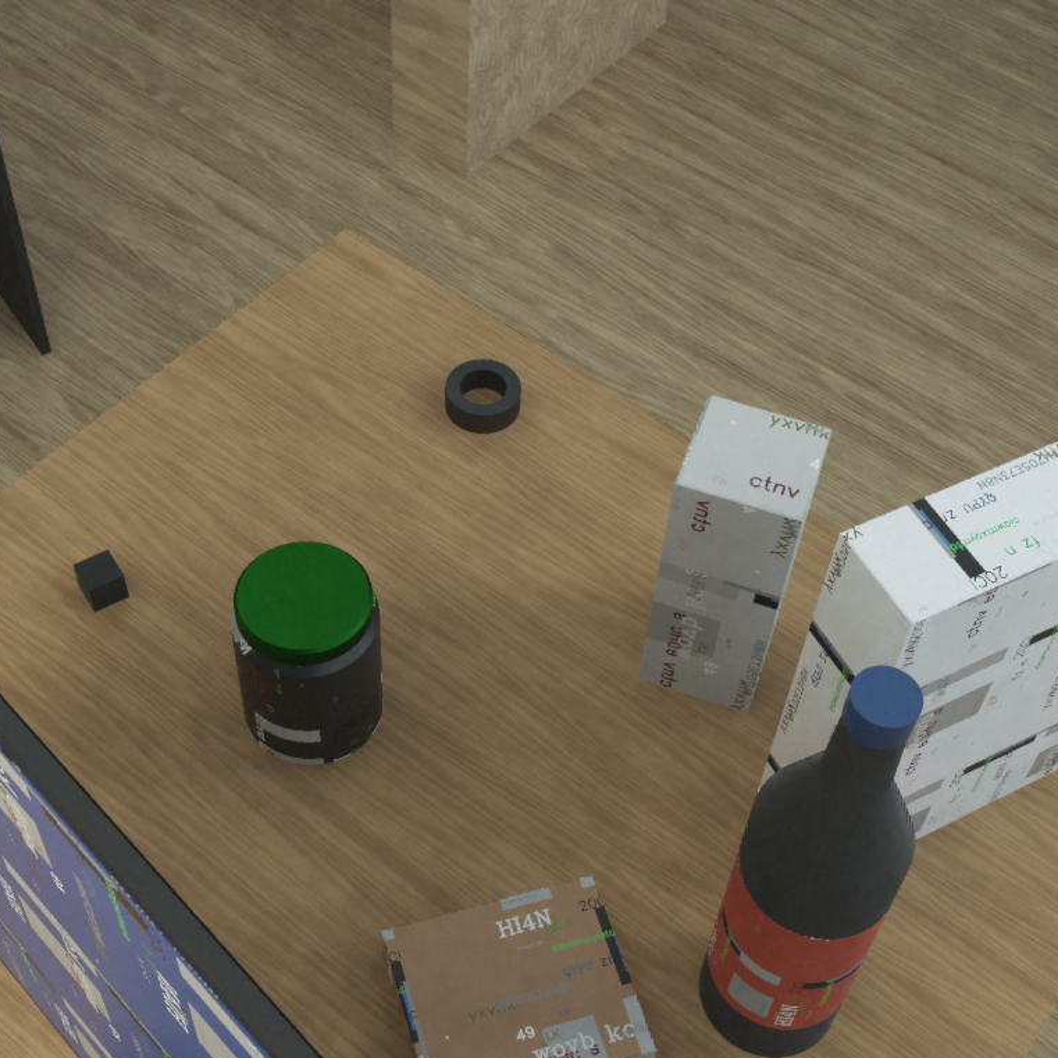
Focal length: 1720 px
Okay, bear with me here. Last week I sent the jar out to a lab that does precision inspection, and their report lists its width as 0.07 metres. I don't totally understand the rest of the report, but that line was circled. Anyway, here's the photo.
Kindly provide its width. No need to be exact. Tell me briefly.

0.07 metres

